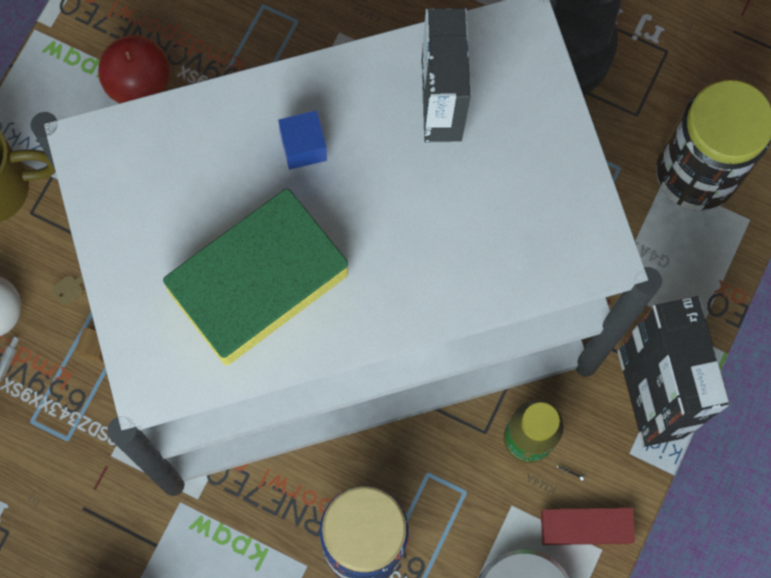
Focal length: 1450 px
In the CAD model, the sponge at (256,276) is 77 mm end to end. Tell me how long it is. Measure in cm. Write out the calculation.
True size = 7.7 cm (your figure)
Answer: 7.7 cm
